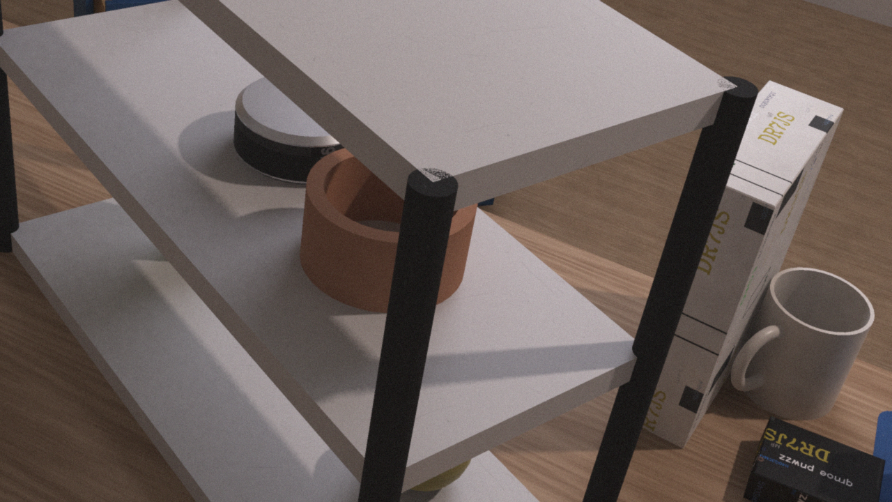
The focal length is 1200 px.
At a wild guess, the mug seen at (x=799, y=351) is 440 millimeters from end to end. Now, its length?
116 millimeters
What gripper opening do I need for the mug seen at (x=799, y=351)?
76 millimeters
